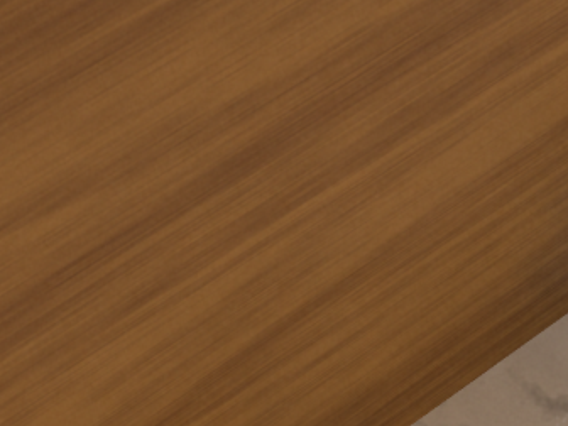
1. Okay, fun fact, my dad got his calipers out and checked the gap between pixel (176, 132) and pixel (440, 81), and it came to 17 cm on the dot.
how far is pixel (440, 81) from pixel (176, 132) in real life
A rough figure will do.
17 cm
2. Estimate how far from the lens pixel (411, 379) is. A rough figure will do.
112 cm
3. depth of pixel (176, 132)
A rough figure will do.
77 cm
